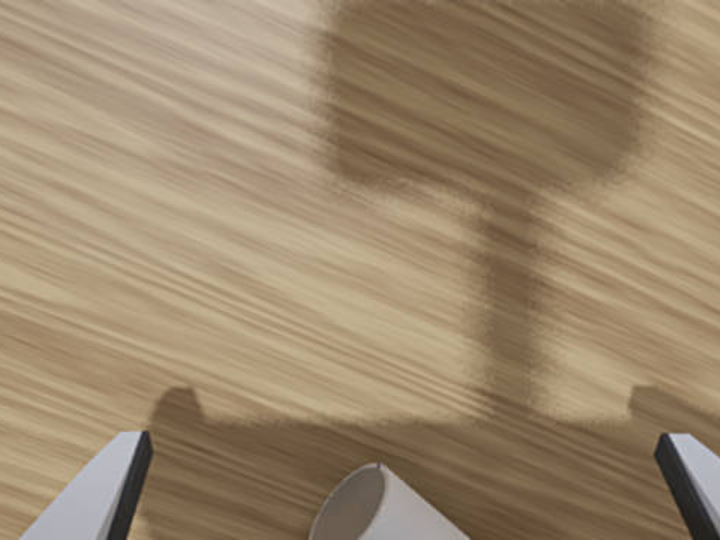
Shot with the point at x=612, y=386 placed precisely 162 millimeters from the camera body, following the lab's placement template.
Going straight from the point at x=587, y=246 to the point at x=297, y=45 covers 74 millimeters.
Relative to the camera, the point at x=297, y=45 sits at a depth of 135 millimeters.
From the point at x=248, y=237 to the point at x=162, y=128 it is 28 millimeters.
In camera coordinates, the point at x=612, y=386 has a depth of 162 millimeters.
